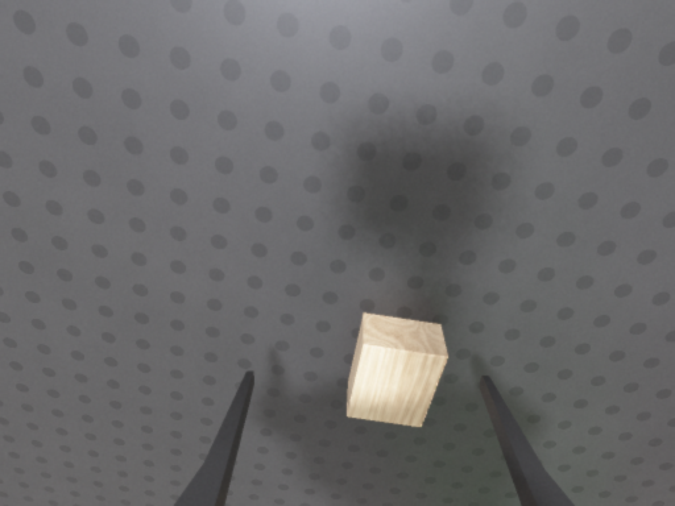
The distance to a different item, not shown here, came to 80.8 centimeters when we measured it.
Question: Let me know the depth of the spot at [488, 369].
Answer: 18.2 centimeters

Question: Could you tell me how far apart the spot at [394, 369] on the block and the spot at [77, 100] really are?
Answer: 14.2 centimeters

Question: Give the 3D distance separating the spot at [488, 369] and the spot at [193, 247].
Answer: 13.4 centimeters

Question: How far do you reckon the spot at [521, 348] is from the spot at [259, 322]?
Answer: 11 centimeters

